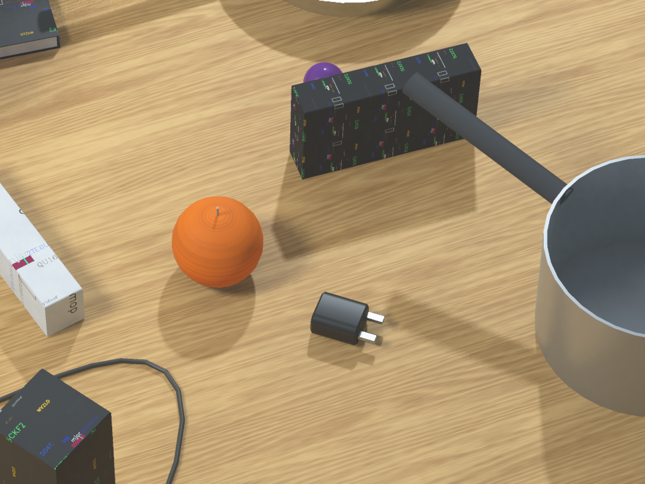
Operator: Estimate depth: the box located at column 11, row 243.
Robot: 2.32 metres
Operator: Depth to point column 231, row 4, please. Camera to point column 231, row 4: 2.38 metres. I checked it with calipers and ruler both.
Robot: 2.38 metres
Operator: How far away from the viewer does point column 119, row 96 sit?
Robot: 2.31 metres
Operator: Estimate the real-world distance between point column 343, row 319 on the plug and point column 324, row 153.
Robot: 0.17 metres
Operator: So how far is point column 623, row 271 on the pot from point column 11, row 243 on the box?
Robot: 0.5 metres
